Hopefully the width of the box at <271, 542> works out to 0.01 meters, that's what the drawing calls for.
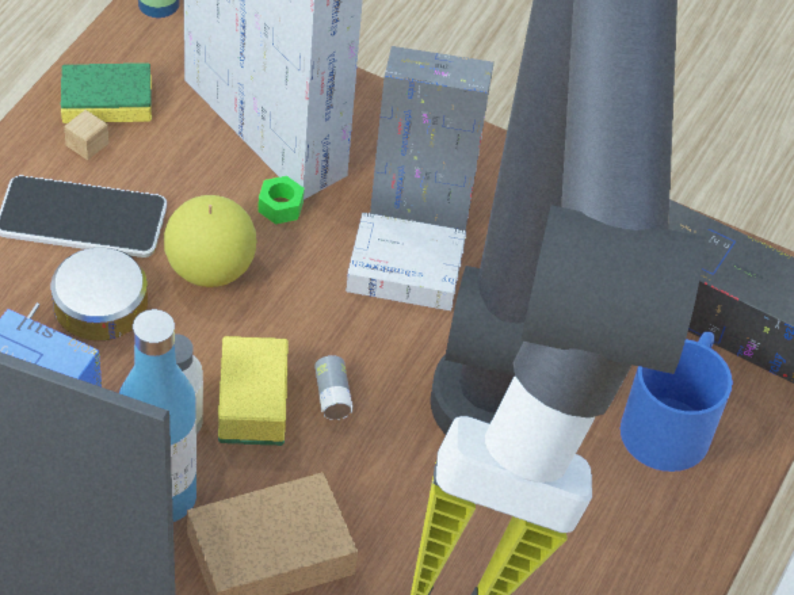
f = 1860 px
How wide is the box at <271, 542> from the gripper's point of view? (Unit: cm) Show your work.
Distance ≈ 149.4 cm
Opposite edges: (257, 491), (287, 592)
Size in pixels = √((287 − 257)² + (592 − 491)²) = 105 px
Real size = distance × size in pixels / focal length = 149.4 × 105 / 1860 = 8.4 cm
